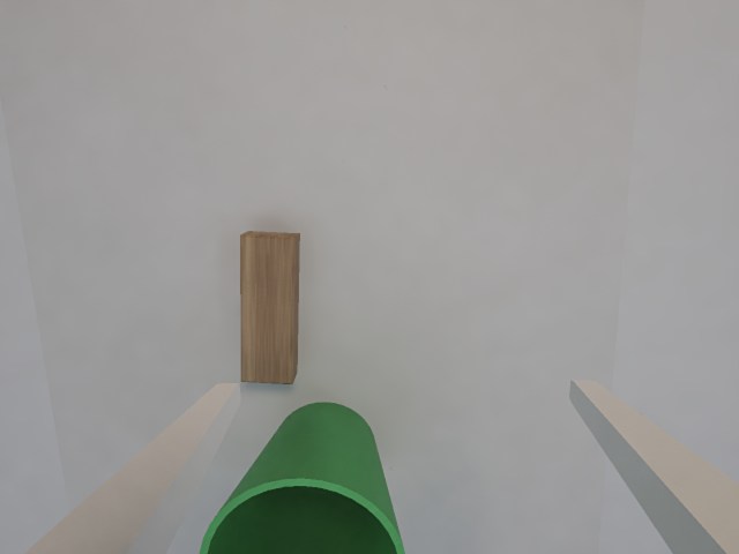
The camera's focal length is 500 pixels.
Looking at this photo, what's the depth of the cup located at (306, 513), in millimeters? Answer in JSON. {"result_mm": 264}
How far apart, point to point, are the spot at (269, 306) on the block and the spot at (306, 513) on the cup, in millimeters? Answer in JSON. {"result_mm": 113}
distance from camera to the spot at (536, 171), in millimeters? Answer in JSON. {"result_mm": 244}
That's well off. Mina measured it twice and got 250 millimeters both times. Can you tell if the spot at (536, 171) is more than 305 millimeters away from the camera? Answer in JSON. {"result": false}
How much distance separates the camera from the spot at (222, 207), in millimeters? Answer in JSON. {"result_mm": 256}
